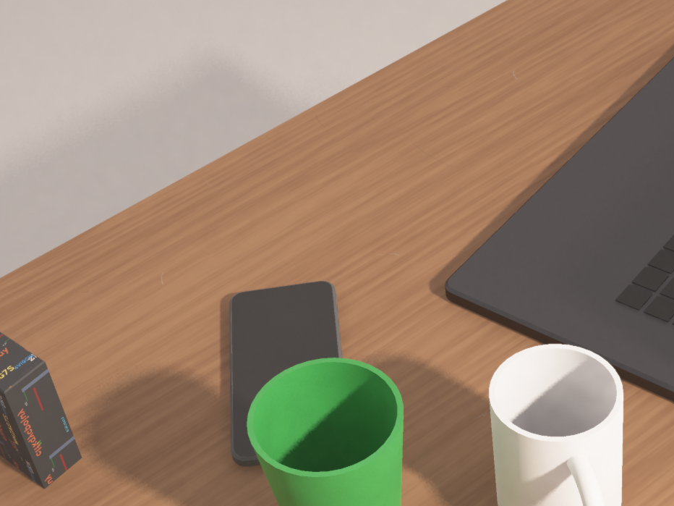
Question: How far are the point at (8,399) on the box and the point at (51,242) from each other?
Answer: 127.6 centimetres

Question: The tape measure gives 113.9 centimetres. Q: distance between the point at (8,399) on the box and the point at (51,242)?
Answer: 113.9 centimetres

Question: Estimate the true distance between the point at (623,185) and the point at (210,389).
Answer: 27.4 centimetres

